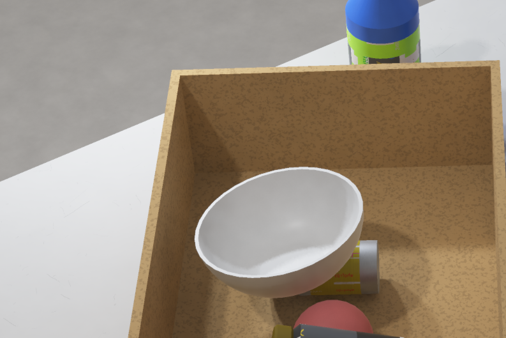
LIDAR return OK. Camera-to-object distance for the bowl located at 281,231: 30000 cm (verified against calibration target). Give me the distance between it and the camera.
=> About 162 cm, going by the photo. Is 30000 cm a typo?
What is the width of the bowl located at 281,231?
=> I'd say 14 cm.
